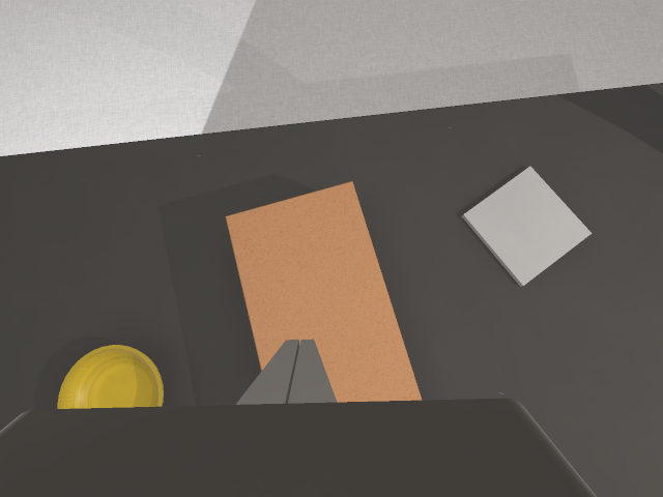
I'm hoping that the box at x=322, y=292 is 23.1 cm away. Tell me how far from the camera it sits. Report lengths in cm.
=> ~29.7 centimetres
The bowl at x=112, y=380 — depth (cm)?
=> ~34.1 centimetres
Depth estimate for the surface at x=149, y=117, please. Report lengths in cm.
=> ~120.8 centimetres
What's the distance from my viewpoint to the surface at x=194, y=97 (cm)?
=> ~121.9 centimetres
